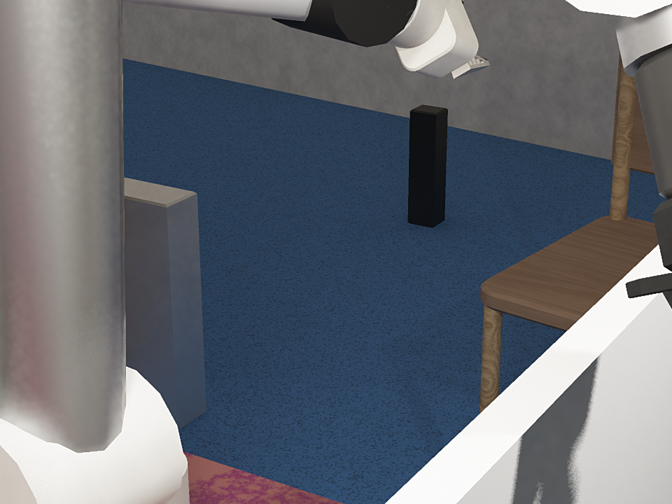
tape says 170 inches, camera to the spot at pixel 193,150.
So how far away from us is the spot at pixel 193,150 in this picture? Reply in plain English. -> 170 inches, as you mentioned.
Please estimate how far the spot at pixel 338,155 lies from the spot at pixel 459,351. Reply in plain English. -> It comes to 58.2 inches.
